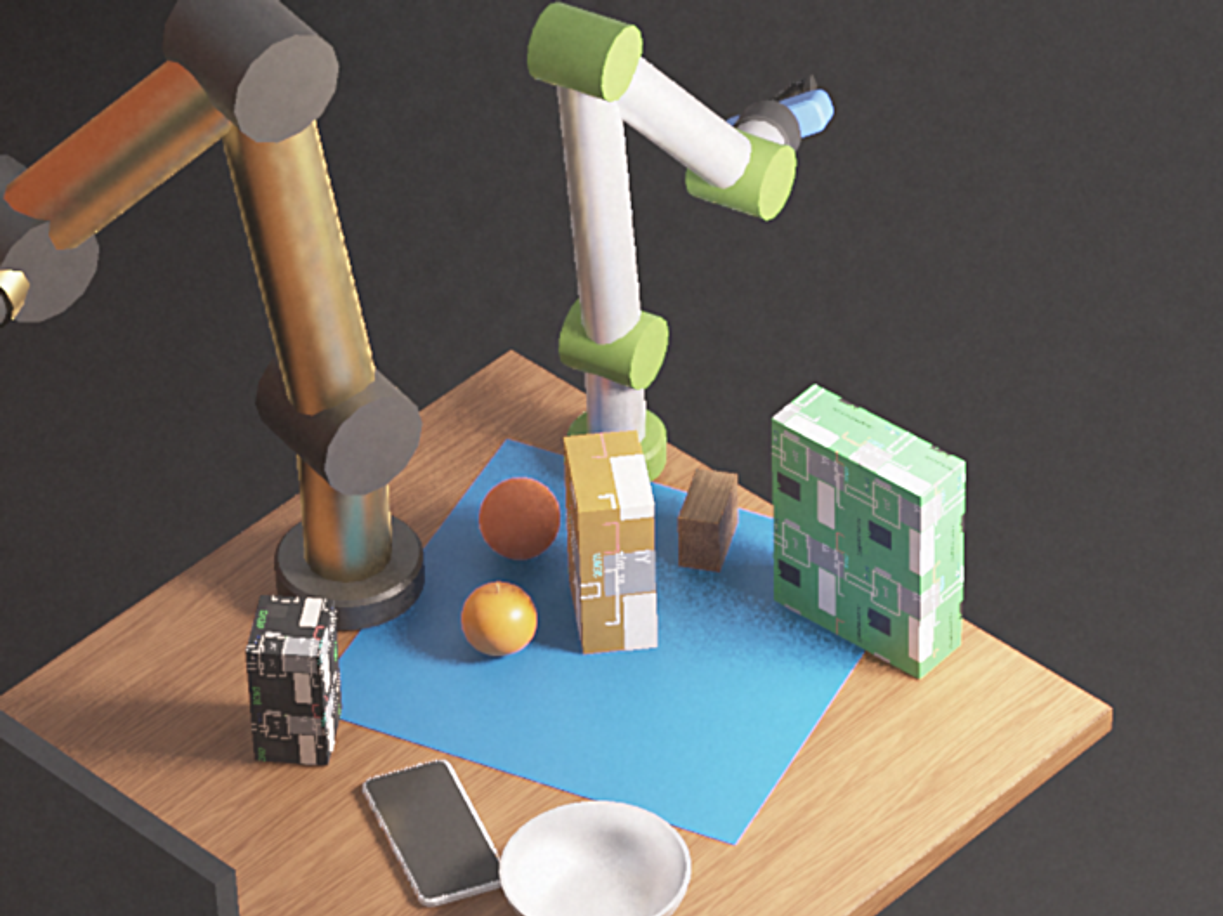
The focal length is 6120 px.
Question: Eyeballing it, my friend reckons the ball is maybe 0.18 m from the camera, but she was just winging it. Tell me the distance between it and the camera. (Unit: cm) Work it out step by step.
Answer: True size ≈ 7.0 cm
Endpoints: (479, 518), (559, 518)
Size in the image = 559 - 479 = 80 px
Distance = focal length * true size / size in the image = 6120 * 7.0 / 80 = 535.5 cm
